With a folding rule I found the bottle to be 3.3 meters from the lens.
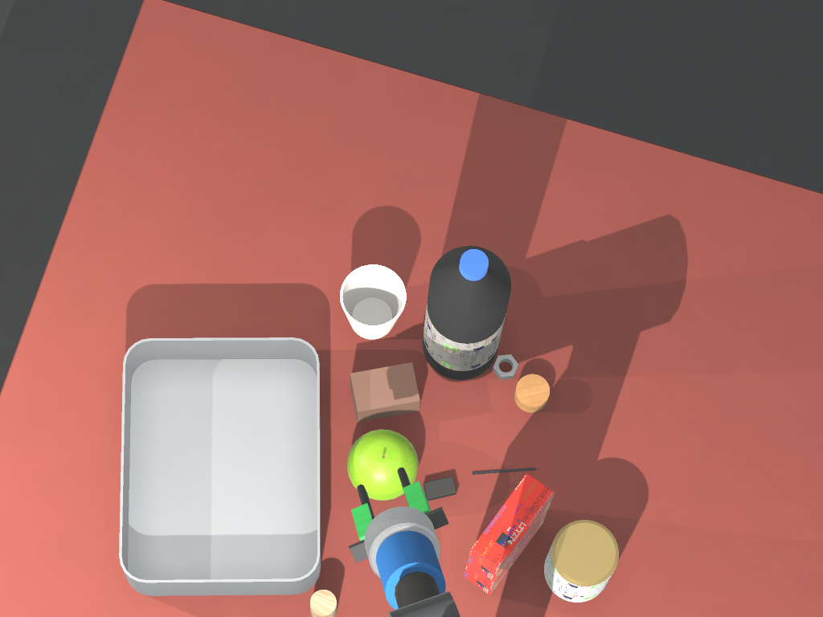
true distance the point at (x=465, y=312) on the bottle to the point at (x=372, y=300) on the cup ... 0.3 meters
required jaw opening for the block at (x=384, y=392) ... 0.1 meters
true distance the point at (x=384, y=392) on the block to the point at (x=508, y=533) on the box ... 0.3 meters
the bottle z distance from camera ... 3.3 meters
